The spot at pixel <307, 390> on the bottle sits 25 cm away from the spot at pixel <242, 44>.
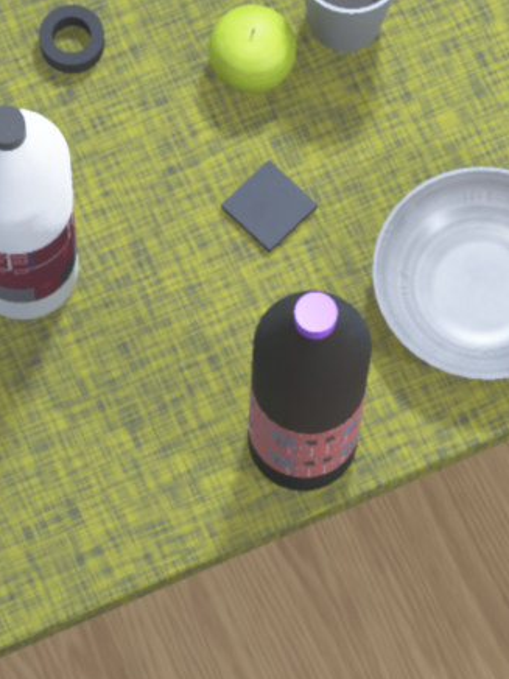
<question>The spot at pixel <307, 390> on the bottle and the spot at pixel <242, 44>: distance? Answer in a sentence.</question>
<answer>It comes to 25 cm.</answer>
